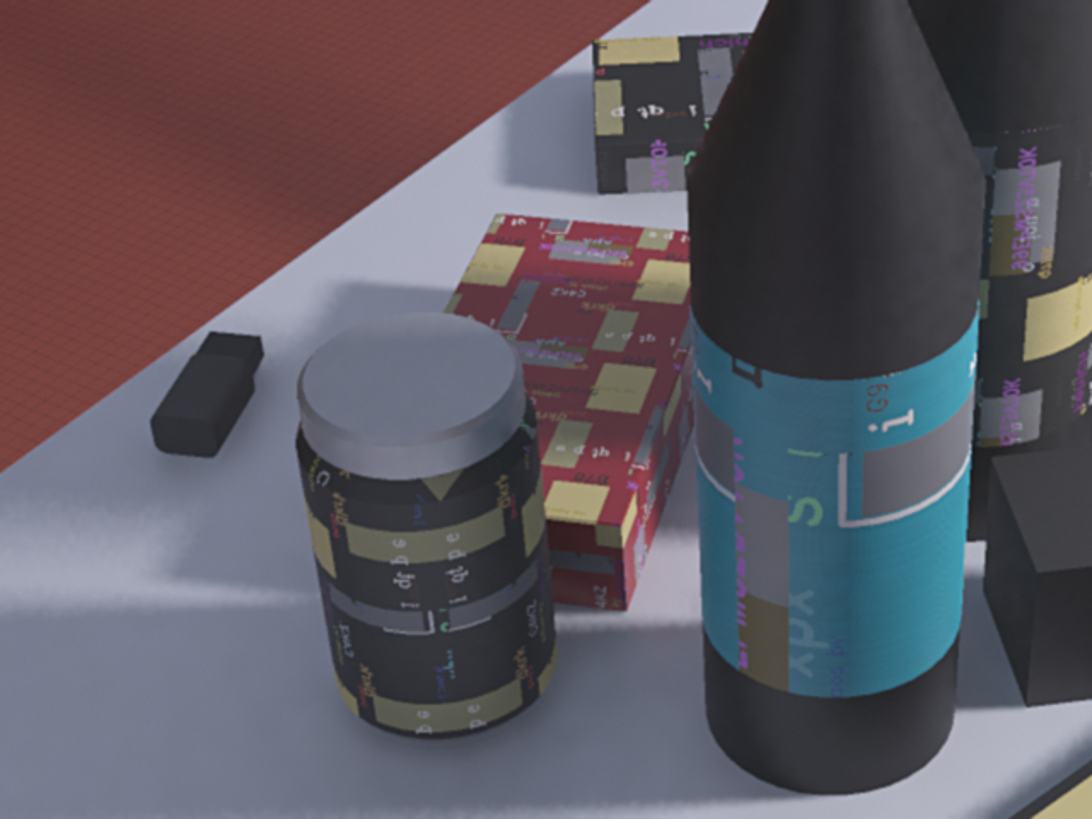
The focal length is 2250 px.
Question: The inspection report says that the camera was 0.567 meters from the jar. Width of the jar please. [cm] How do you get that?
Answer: Distance from the camera = 56.7 cm (given)
Opposite edges: (313, 544), (544, 506)
Span in the image = sqrt((544 - 313)**2 + (544 - 506)**2) = 234 px
True span = distance from the camera * span in the image / focal length = 56.7 * 234 / 2250 = 5.9 cm
